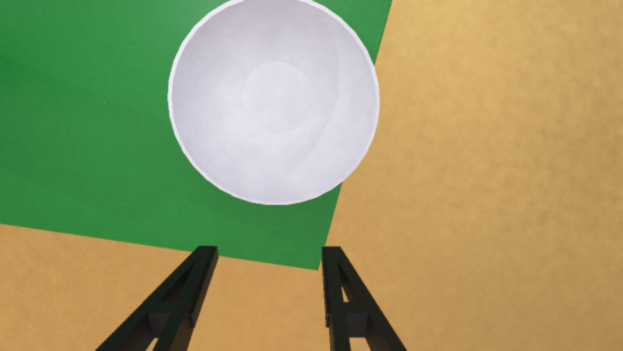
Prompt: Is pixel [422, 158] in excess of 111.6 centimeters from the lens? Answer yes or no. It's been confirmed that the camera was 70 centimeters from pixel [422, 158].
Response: No.

